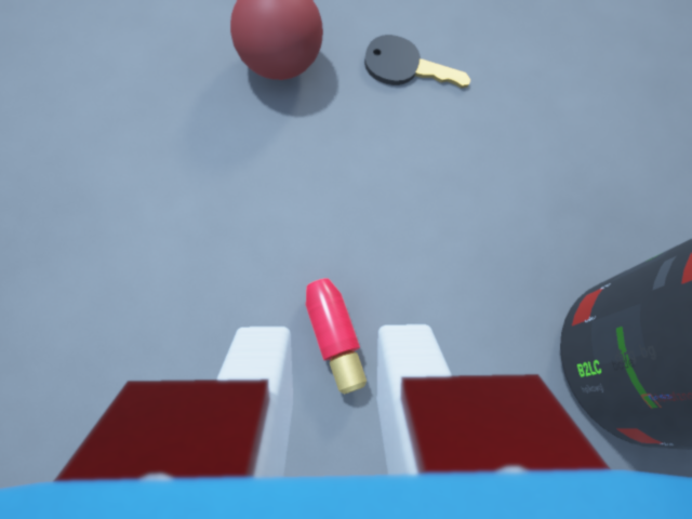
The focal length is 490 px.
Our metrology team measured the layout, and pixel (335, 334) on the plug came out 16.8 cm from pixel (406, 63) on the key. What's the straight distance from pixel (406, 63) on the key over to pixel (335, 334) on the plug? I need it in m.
0.168 meters

